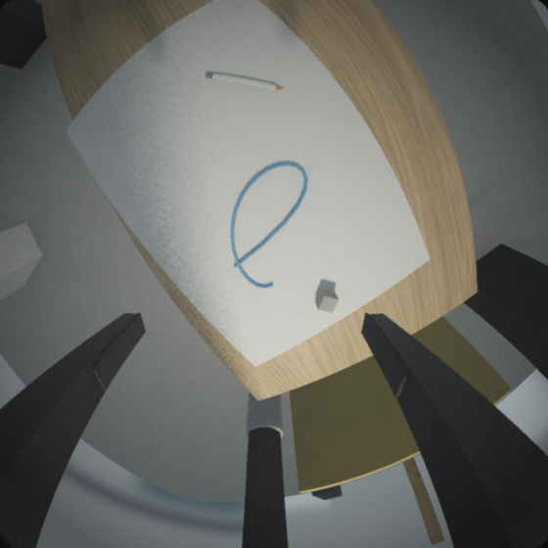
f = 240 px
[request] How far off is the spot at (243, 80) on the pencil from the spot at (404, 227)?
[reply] 30.6 centimetres
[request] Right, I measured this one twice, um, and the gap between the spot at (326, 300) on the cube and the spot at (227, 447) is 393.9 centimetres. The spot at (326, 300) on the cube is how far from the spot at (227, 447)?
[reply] 393.9 centimetres
